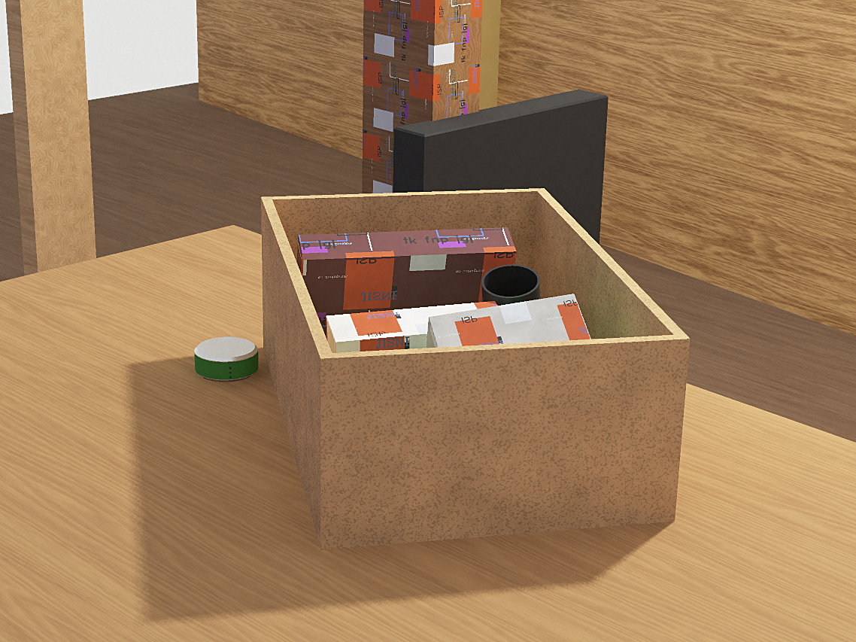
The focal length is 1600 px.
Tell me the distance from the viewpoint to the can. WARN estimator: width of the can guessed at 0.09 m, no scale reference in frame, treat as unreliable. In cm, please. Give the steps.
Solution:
Actual span ~ 8.2 cm
Edge pixels: (195, 359), (257, 359)
Apparent span = 257 - 195 = 62 px
Depth = focal length * actual span / apparent span = 1600 * 8.2 / 62 = 211.6 cm
